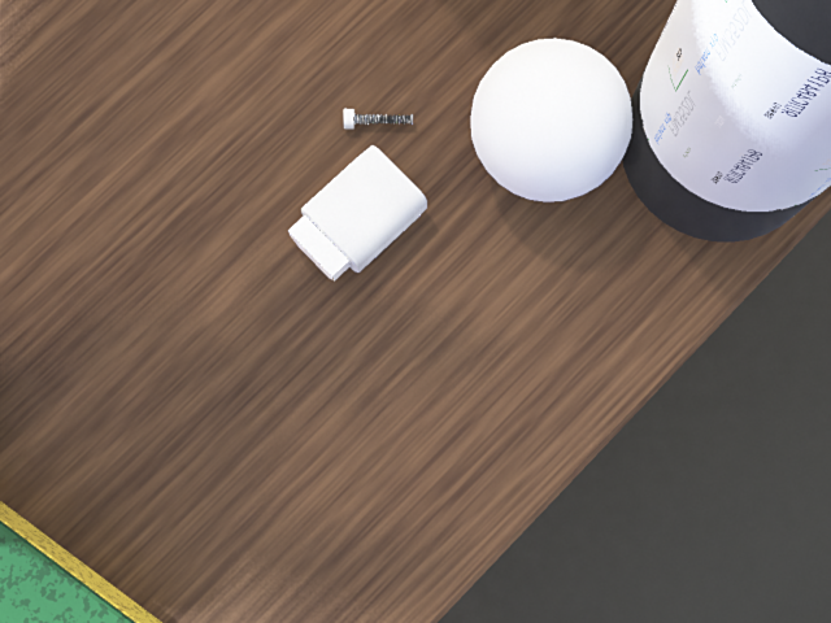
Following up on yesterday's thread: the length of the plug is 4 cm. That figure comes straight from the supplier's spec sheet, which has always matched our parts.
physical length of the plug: 4 cm.
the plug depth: 35 cm.
